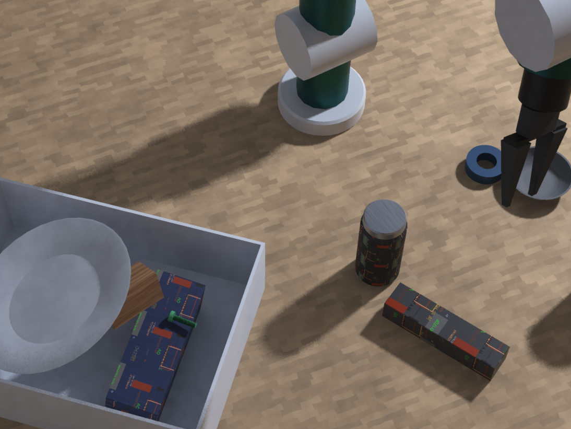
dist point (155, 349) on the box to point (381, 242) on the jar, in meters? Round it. Estimated: 0.3 m.
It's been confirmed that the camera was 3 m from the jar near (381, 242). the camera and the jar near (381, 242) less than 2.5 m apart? No
